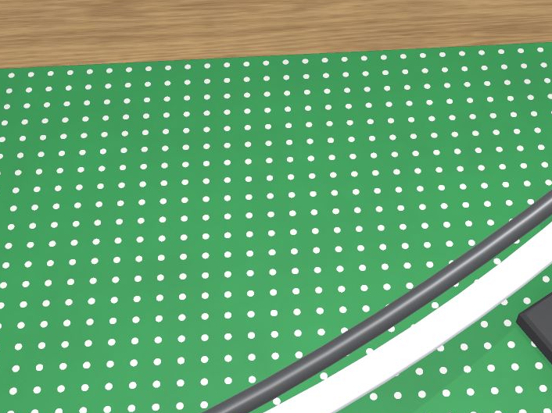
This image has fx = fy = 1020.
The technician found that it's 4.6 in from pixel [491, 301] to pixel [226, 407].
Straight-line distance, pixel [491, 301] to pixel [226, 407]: 4.6 in.
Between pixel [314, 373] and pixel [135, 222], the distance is 10.9 in.
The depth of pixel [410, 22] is 61 in.
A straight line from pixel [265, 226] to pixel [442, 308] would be 8.5 in long.
